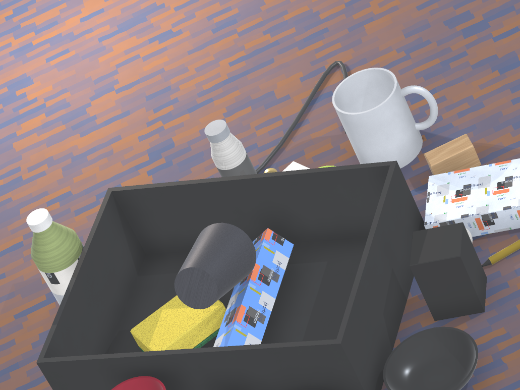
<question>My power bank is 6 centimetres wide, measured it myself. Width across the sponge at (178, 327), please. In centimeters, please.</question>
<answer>11 centimetres.</answer>
